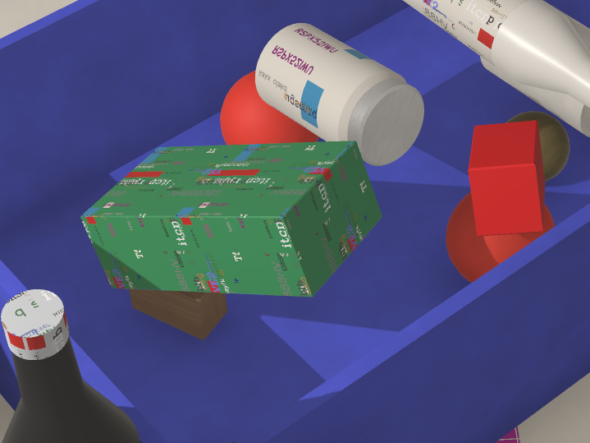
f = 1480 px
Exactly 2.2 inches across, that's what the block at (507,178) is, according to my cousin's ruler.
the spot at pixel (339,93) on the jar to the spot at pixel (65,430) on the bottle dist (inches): 17.4
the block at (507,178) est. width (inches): 2.2
